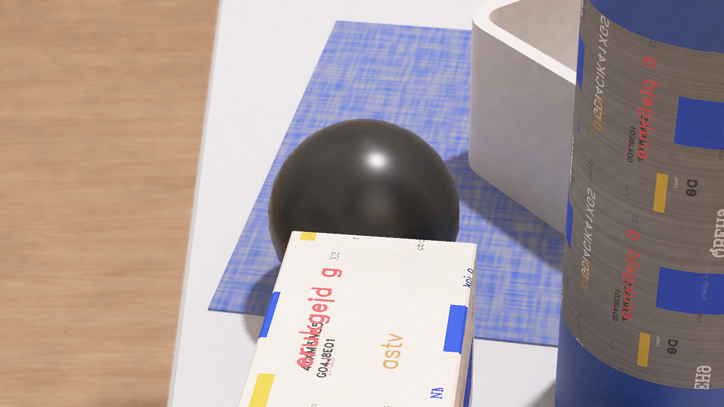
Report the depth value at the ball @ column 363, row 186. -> It's 50.8 centimetres away.
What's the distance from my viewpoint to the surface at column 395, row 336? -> It's roughly 43.7 centimetres from the lens.
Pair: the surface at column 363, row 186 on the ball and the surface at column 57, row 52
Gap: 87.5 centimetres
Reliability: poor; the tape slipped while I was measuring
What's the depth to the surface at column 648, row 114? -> 40.8 centimetres or so.
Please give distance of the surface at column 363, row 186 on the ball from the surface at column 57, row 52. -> Around 165.5 centimetres.
